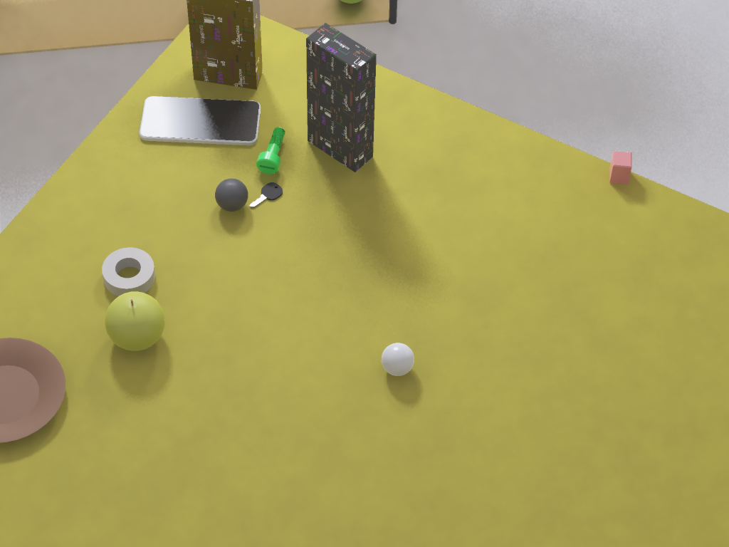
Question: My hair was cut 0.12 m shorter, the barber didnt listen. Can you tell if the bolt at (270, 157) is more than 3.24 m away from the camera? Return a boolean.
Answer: false

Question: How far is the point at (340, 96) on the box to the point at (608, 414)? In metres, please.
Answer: 0.52 m

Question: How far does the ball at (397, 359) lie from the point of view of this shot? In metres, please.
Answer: 2.04 m

